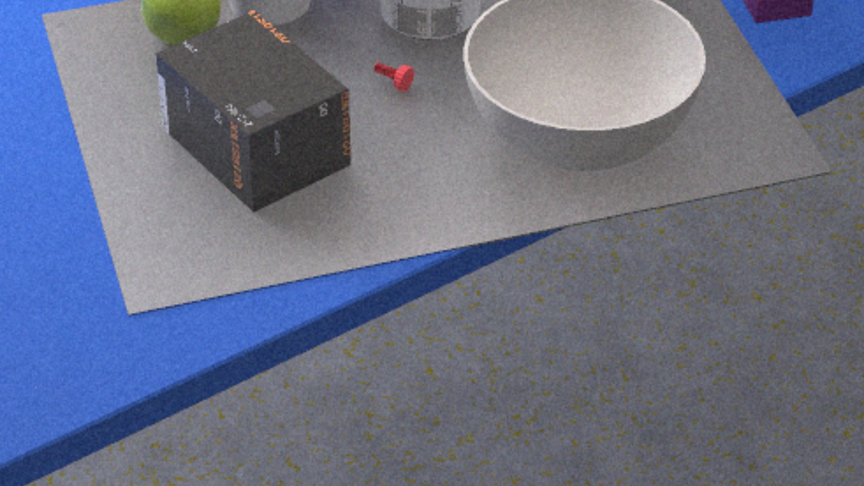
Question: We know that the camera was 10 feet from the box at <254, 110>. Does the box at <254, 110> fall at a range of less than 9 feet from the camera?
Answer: Nope

